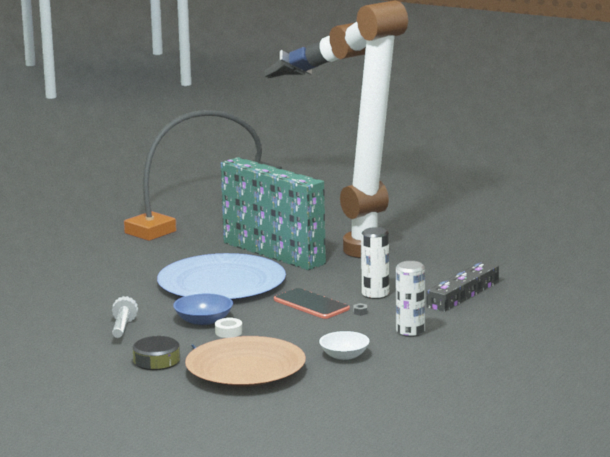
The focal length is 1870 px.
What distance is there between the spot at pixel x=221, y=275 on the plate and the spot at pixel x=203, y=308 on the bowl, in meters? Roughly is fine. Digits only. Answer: 0.2
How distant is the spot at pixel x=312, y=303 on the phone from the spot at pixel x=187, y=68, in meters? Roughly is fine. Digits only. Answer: 1.7
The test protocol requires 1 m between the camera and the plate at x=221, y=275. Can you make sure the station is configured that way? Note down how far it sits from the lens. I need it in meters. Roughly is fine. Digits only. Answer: 3.8
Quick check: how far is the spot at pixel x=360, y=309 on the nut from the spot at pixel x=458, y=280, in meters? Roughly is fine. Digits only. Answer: 0.2
